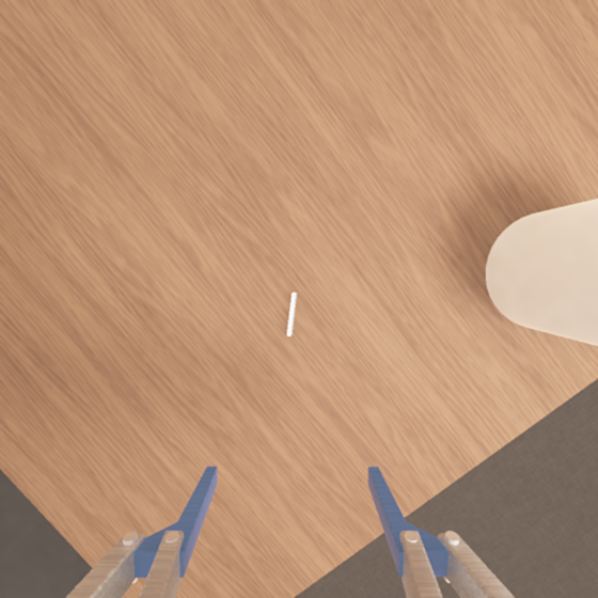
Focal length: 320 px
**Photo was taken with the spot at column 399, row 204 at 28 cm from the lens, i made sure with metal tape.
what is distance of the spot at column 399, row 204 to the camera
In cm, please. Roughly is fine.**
28 cm.

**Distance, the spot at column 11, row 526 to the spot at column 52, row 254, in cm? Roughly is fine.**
51 cm.

